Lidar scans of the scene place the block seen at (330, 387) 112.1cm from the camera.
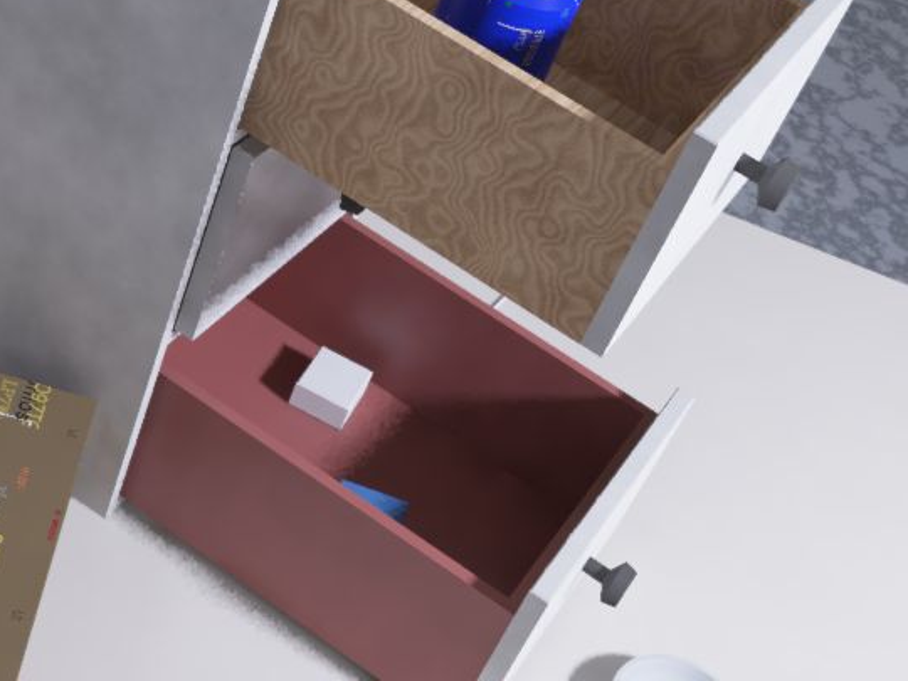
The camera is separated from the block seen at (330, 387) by 112.1cm.
